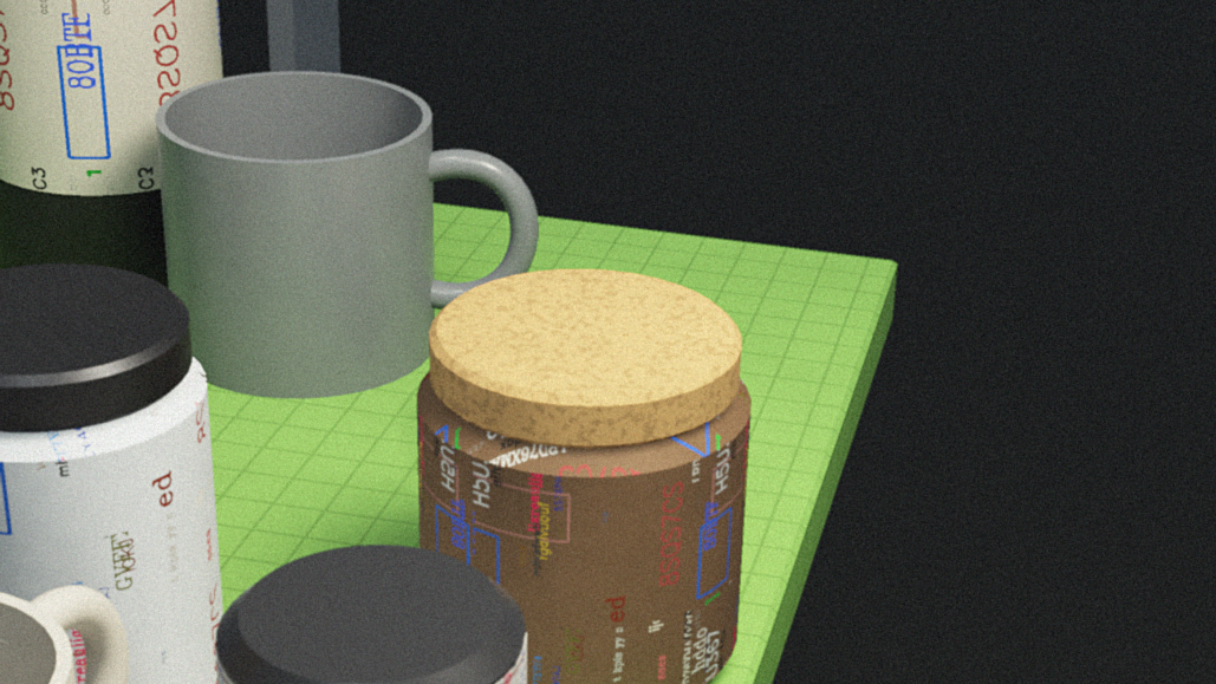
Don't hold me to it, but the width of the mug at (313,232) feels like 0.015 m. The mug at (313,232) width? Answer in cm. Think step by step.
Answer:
Distance ≈ 74.4 cm
Opposite edges: (166, 245), (537, 215)
Size in pixels = √((537 − 166)² + (245 − 215)²) = 372 px
Focal length ≈ 2200 px
Physical size = distance × size in pixels ÷ focal length = 74.4 × 372 ÷ 2200 = 12.6 cm
